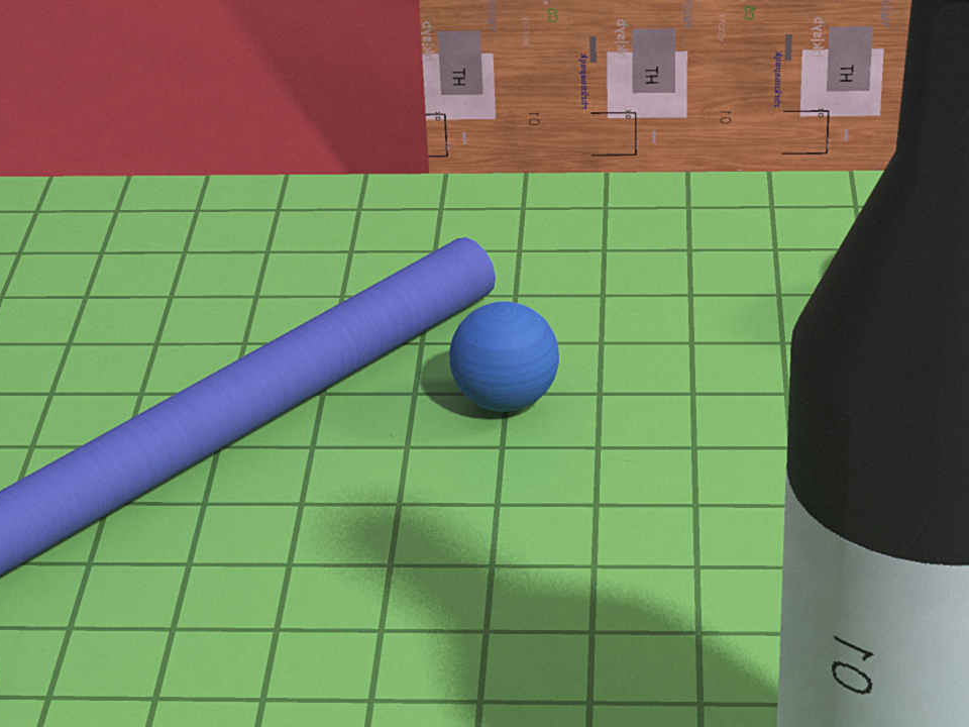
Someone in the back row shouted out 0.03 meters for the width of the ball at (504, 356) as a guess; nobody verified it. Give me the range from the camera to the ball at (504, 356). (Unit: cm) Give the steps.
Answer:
Real span ≈ 3.9 cm
Opposite edges: (449, 356), (558, 356)
Span in the image = 558 - 449 = 109 px
Focal length ≈ 2480 px
Depth = focal length * real span / span in the image = 2480 * 3.9 / 109 = 88.7 cm
